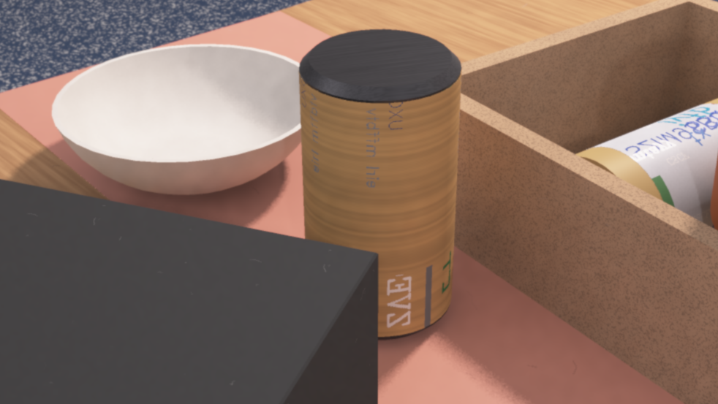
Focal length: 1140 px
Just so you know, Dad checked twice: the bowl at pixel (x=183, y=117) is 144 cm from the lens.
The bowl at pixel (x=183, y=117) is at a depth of 144 cm.
